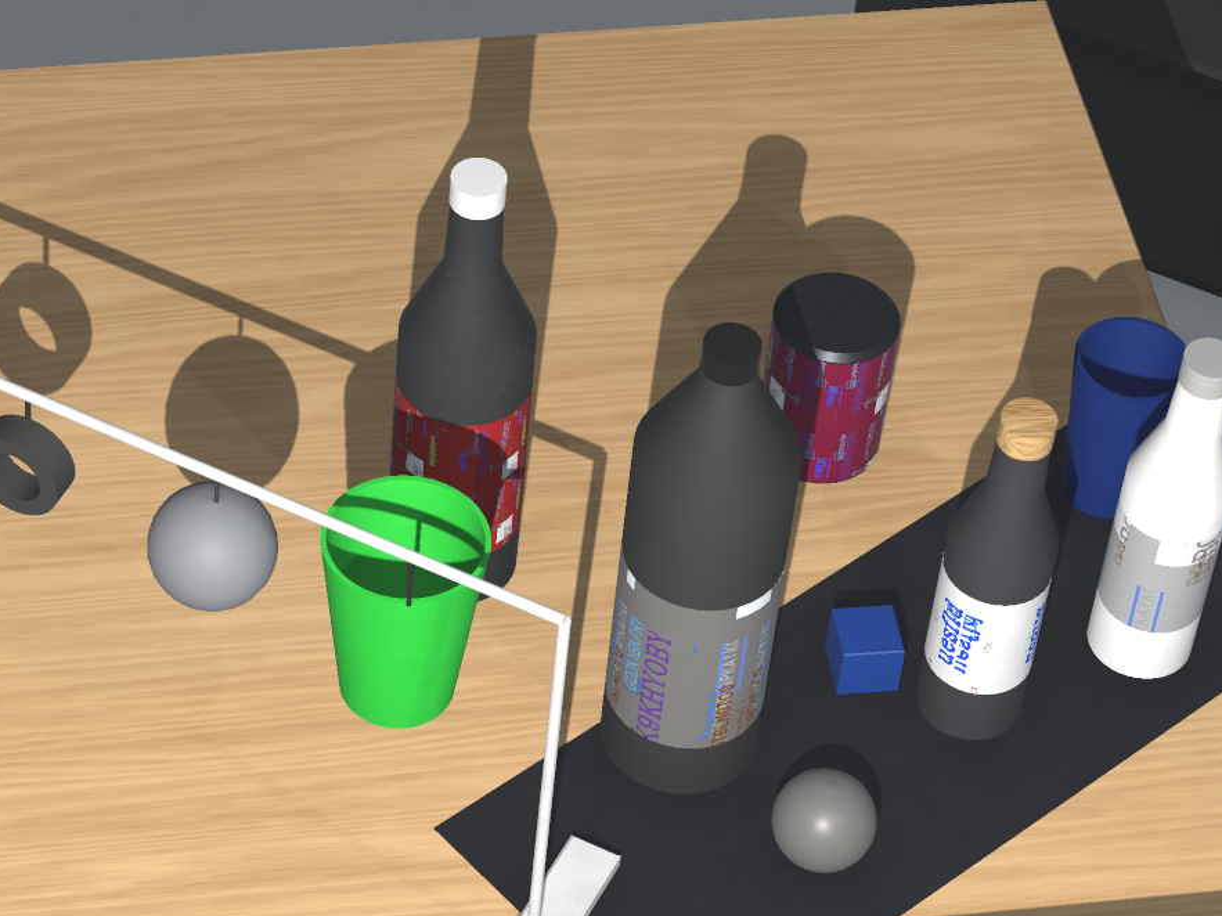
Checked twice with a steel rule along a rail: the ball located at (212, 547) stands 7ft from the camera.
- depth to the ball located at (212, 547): 7ft
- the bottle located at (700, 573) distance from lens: 7.3ft
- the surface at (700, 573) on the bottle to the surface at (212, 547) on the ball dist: 0.9ft
